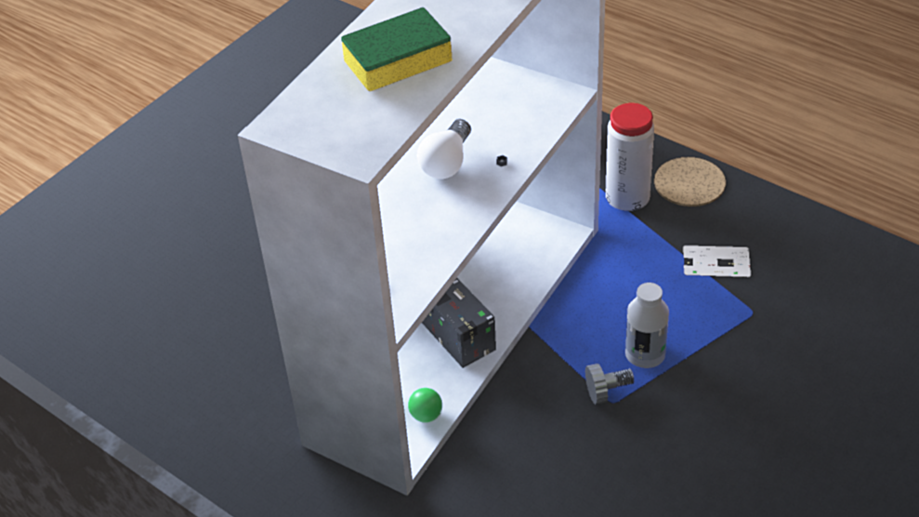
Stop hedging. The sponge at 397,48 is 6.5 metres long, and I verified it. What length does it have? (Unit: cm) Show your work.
6.5 metres can't be right, so I'll go by the picture.
Distance from the camera ~ 142.5 cm
Endpoints: (349, 66), (445, 30)
Size in pixels = sqrt((445 - 349)**2 + (66 - 30)**2) = 103 px
Focal length ~ 1420 px
True size = distance from the camera * size in pixels / focal length = 142.5 * 103 / 1420 = 10.3 cm
